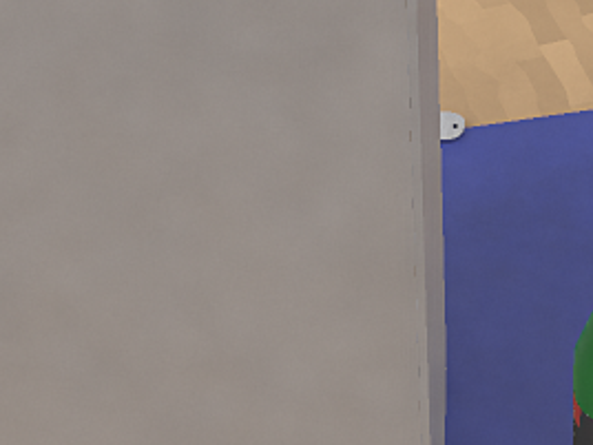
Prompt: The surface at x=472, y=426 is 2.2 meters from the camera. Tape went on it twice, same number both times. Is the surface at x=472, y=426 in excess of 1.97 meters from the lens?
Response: yep

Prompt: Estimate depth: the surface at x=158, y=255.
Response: The depth is 1.76 meters.

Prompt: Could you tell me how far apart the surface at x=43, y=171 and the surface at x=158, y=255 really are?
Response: I get 0.09 meters.

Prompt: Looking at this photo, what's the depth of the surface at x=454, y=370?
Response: That's 2.25 meters.

